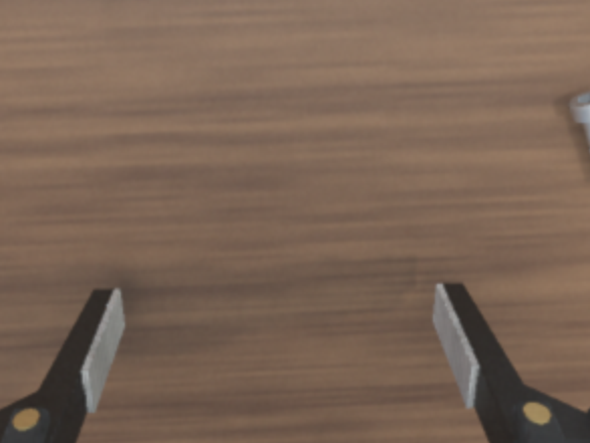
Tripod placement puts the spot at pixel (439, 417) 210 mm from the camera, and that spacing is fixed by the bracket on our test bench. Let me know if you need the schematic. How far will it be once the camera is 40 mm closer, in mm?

170 mm

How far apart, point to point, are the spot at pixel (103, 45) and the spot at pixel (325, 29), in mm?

around 55 mm

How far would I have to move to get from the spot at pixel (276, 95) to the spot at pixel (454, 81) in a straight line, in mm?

around 46 mm

